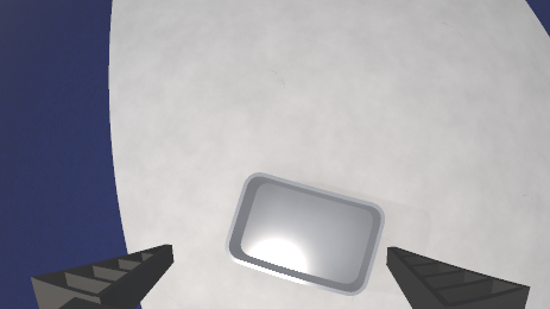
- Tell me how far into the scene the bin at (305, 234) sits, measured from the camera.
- About 44.8 centimeters.
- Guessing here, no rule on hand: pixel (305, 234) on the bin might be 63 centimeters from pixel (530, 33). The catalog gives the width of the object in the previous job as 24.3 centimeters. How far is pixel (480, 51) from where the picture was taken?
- About 47.6 centimeters.
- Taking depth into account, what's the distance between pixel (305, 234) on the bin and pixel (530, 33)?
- About 62.2 centimeters.
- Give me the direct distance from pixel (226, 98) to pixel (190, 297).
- About 33.7 centimeters.
